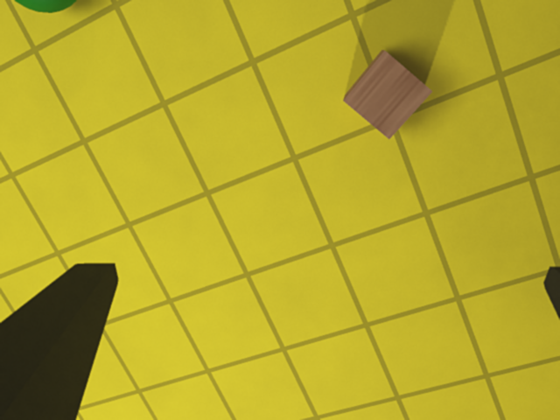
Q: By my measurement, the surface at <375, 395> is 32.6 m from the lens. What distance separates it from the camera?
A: It looks closer to 32.6 cm, so I'd double-check that 32.6 m.
